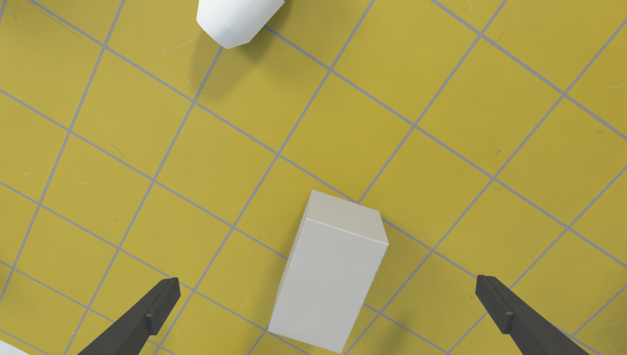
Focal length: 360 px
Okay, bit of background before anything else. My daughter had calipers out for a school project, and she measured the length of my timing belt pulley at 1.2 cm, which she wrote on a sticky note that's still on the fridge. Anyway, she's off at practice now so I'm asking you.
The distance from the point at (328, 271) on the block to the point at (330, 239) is 1.3 cm.
